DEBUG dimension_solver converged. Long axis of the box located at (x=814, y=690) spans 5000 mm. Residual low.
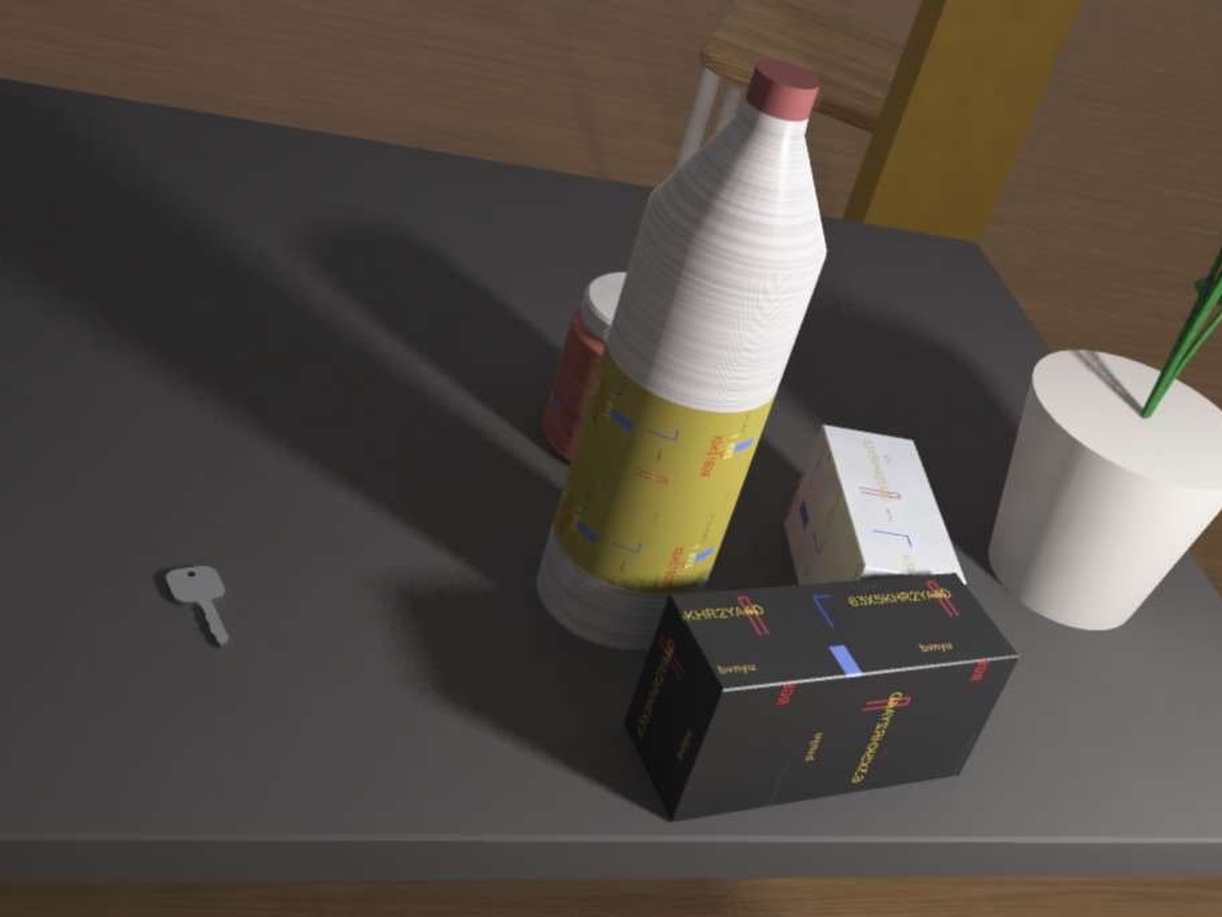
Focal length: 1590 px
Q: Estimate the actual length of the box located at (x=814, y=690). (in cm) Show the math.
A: 5000 mm can't be right, so I'll go by the picture.
Depth ≈ 78.2 cm
Opposite edges: (626, 716), (1015, 652)
Span in the image = √((1015 − 626)² + (716 − 652)²) = 394 px
Physical span = depth × span in the image ÷ focal length = 78.2 × 394 ÷ 1590 = 19.4 cm
